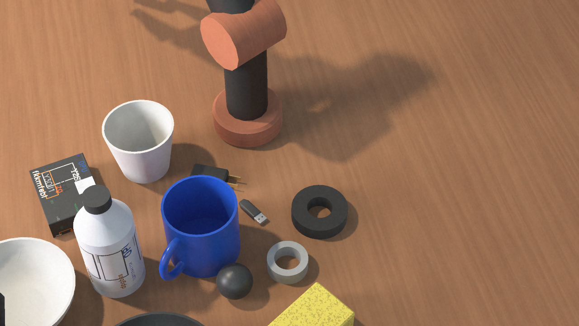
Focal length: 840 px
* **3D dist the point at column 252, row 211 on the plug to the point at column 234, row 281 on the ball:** 12.5 centimeters.
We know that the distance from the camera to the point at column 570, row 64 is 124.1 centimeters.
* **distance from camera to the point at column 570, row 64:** 124.1 centimeters.
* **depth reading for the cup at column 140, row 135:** 111.8 centimeters.
